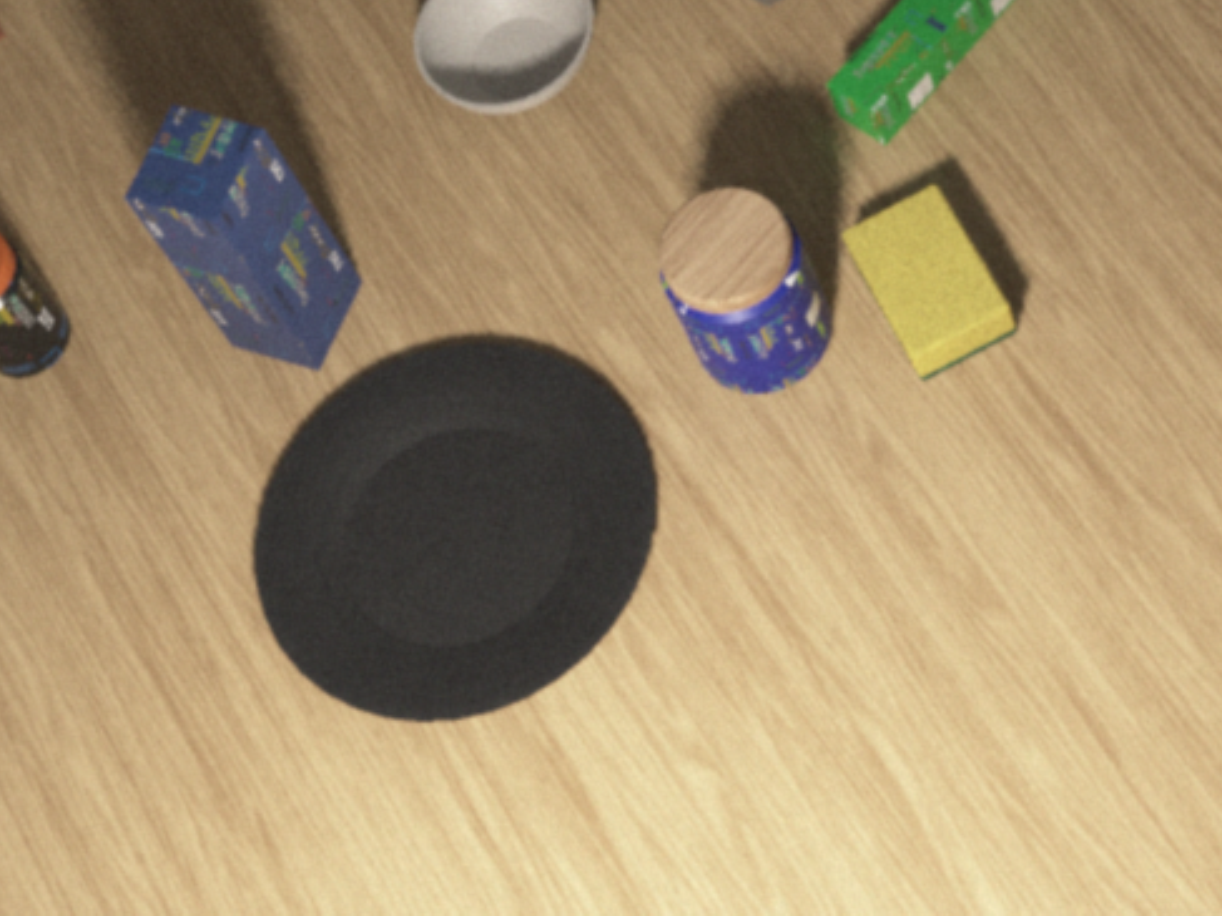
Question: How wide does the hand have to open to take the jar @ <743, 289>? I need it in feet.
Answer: 0.3 feet

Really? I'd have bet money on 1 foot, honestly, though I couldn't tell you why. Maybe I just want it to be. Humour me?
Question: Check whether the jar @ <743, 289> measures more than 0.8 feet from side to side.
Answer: nope

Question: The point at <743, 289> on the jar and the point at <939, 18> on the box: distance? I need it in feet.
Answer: 0.9 feet

